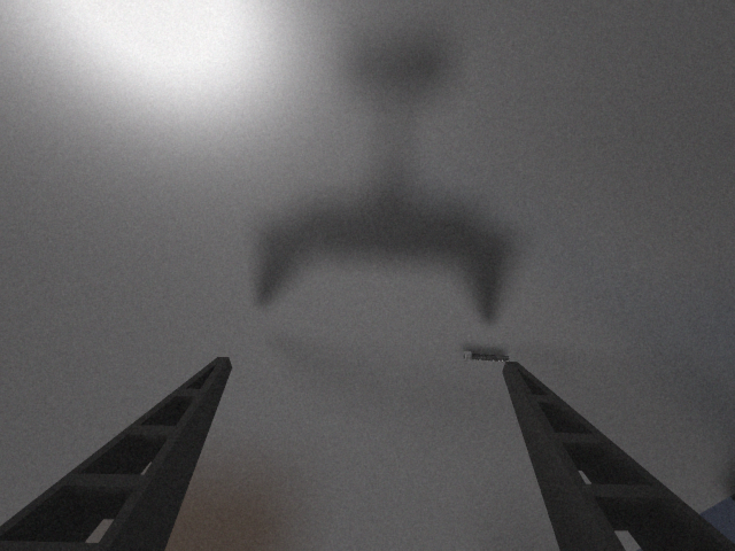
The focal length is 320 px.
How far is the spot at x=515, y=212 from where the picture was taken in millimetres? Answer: 108 mm
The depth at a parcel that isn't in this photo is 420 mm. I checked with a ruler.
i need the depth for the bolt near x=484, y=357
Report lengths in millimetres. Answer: 140 mm
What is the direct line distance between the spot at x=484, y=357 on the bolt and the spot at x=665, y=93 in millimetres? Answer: 105 mm
